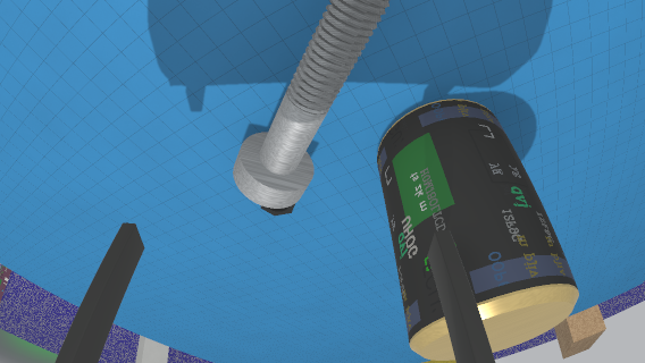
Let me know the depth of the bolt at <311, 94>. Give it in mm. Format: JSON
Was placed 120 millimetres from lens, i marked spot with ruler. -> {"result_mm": 120}
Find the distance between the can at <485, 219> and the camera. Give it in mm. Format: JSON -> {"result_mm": 108}
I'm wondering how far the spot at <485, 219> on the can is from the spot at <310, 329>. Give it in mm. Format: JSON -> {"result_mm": 298}
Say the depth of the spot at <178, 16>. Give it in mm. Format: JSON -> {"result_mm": 118}
